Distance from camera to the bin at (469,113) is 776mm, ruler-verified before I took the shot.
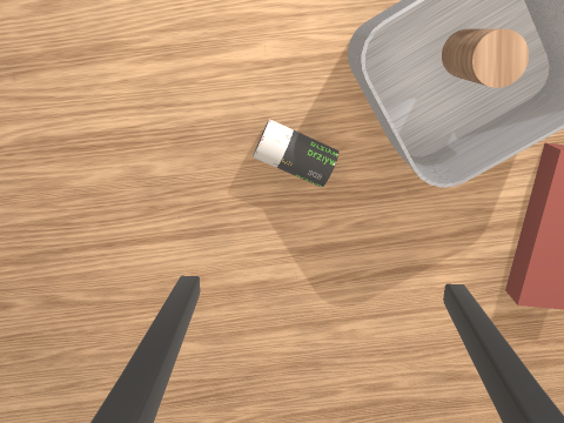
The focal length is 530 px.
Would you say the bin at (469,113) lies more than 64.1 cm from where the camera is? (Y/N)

Y

